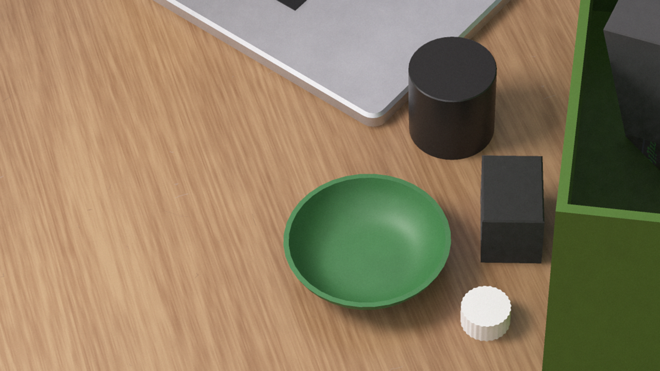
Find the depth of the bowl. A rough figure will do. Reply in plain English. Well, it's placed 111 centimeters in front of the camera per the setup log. In camera coordinates, the bowl has a depth of 111 centimeters.
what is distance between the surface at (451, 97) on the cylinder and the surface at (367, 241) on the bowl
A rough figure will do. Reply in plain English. The straight-line distance between the surface at (451, 97) on the cylinder and the surface at (367, 241) on the bowl is 10 centimeters.
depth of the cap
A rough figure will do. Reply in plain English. The depth of the cap is 106 centimeters.
